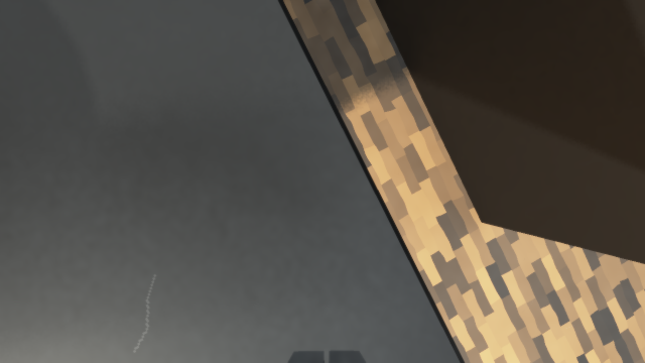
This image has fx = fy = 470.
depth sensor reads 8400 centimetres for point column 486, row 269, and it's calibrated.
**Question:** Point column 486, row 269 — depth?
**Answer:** Roughly 97.6 centimetres. The 8400 centimetres figure must have the wrong number or unit.

